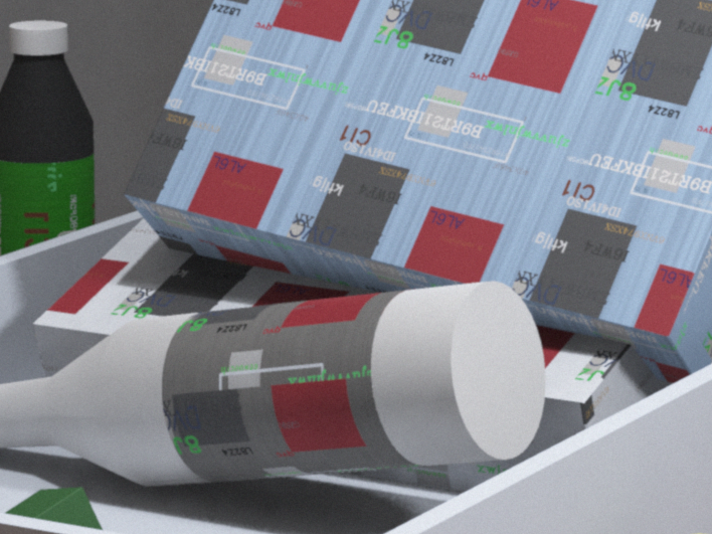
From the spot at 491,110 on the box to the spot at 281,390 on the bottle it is 0.19 meters.
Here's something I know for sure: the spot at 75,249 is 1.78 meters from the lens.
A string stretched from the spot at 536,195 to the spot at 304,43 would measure 0.14 meters.
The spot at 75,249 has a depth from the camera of 1.78 meters.
